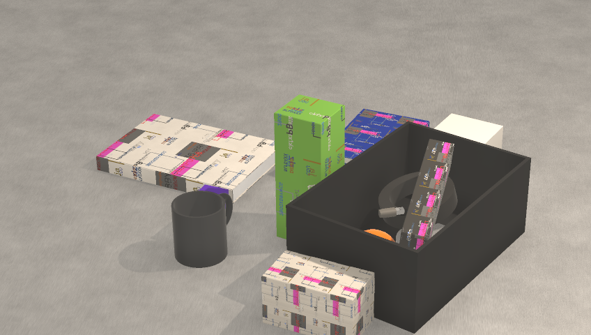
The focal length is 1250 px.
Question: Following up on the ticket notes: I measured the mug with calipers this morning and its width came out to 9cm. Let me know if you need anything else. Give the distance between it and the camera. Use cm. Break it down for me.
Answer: Physical span = 9.0 cm (given)
Edge pixels: (173, 229), (226, 229)
Span in the image = 226 - 173 = 53 px
Depth = focal length · physical span / span in the image = 1250 · 9.0 / 53 = 212.3 cm
